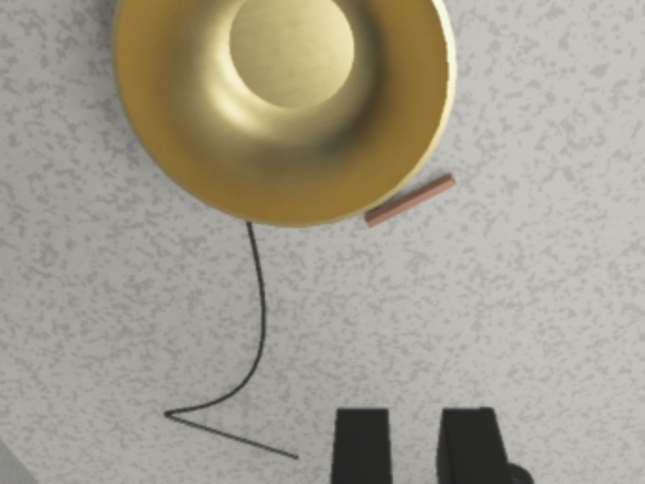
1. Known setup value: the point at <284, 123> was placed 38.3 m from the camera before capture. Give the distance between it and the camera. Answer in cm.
It looks closer to 38.3 cm, so I'd double-check that 38.3 m.
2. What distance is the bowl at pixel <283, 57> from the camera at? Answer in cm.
It's 36.3 cm away.
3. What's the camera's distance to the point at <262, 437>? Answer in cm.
I'd say 55.2 cm.
